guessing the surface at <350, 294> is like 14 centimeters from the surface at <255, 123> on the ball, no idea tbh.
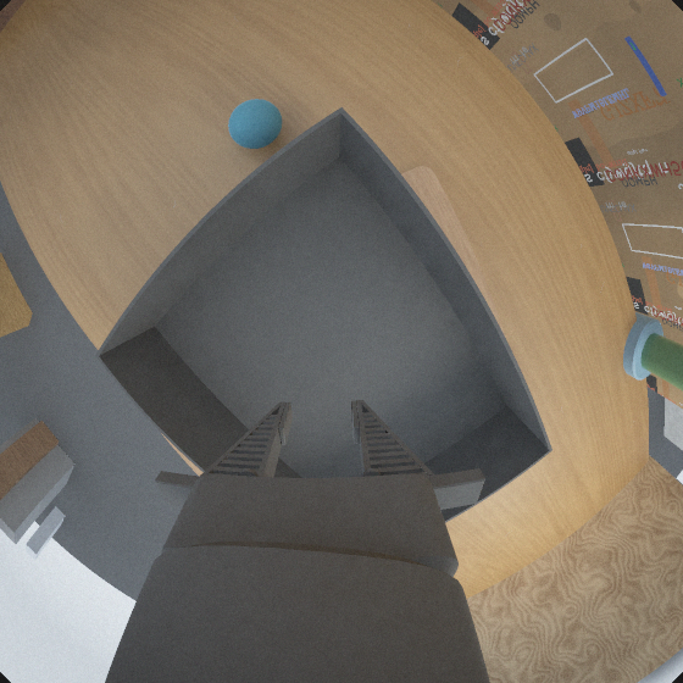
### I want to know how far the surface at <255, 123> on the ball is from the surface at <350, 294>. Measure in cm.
About 16 centimeters.

